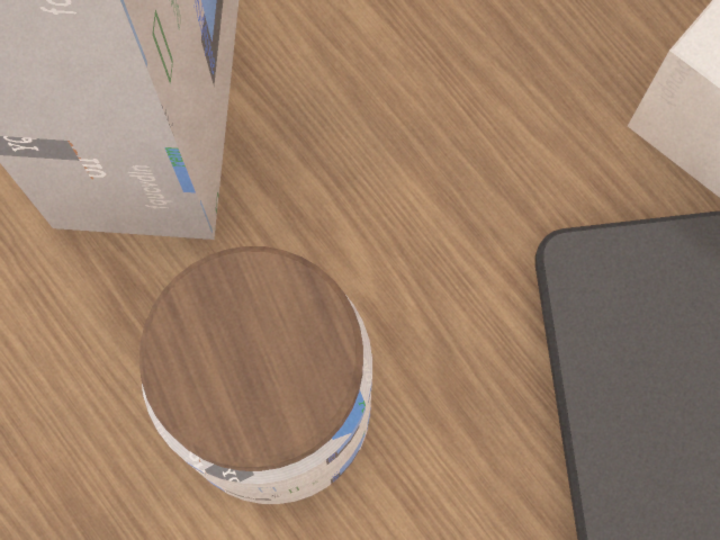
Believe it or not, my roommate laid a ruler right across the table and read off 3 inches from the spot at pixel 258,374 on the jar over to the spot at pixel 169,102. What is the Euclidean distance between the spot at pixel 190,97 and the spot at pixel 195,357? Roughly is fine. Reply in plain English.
3 inches
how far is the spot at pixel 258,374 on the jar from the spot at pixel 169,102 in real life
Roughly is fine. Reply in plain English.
3 inches
